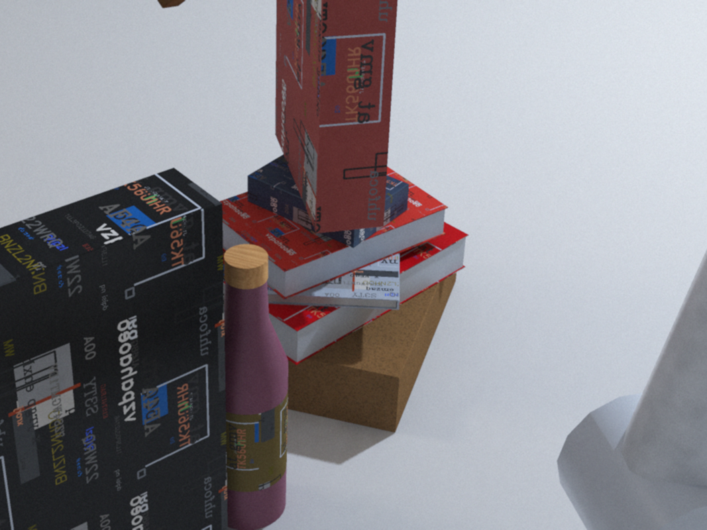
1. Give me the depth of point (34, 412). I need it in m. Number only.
0.828
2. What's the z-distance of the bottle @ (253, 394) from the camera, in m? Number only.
0.952
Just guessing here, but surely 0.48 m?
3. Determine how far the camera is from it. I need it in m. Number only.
0.952
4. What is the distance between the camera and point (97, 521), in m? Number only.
0.912
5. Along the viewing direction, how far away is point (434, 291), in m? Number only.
1.195
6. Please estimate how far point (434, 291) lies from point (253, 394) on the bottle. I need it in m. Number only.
0.289
